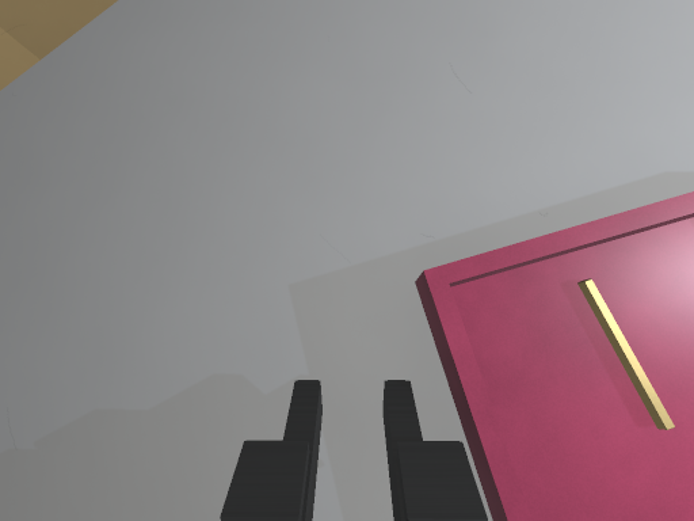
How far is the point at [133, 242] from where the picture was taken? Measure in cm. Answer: 18
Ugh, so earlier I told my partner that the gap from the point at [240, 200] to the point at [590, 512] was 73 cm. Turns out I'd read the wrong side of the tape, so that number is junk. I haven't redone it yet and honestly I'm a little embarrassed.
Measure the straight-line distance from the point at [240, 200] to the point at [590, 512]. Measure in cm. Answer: 22
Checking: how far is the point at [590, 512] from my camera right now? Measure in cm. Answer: 13
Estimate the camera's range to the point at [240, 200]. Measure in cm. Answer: 18
